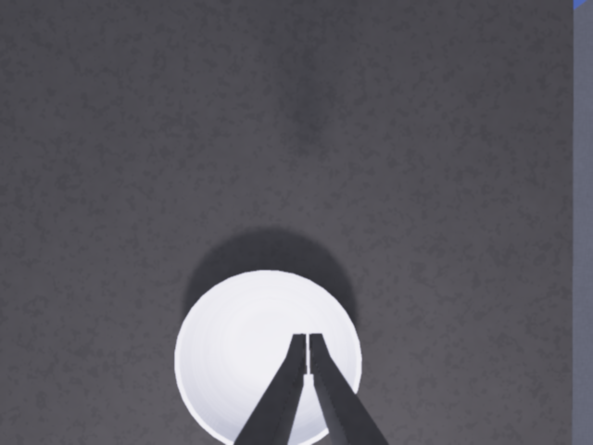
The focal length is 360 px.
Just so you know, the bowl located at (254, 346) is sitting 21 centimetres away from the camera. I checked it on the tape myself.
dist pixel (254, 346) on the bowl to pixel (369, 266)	8.1 centimetres
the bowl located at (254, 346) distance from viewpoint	21 centimetres
